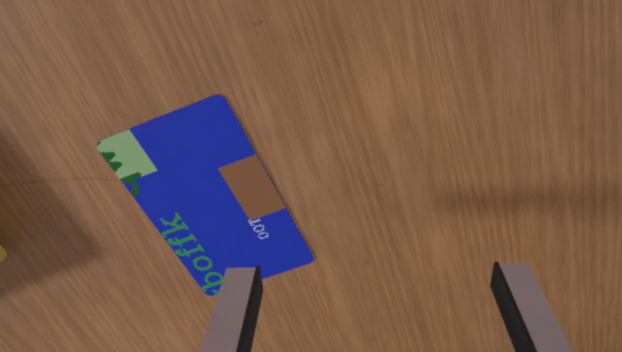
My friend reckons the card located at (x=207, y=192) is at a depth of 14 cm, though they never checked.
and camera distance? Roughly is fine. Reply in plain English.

About 20 cm from the camera.

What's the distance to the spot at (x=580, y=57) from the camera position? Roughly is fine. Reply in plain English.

About 16 cm from the camera.

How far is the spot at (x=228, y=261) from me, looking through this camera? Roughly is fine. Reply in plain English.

Somewhere near 22 cm.

